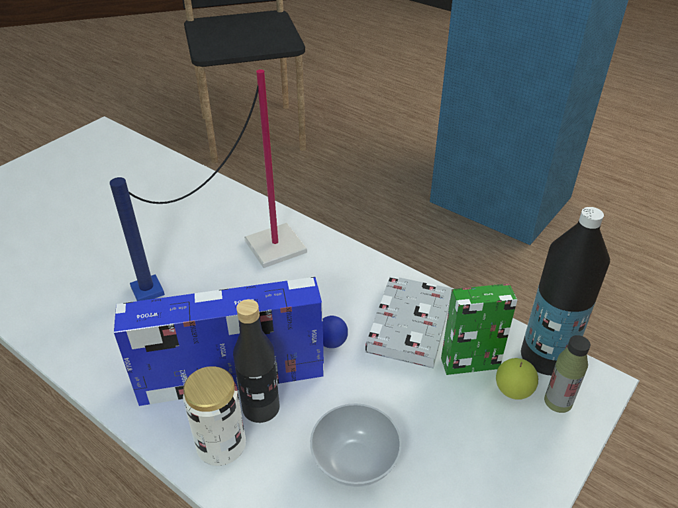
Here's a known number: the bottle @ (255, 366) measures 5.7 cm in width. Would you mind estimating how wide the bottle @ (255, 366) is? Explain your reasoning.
Physical size ≈ 5.7 cm (given)
There's nothing to calculate: the width is 5.7 cm.
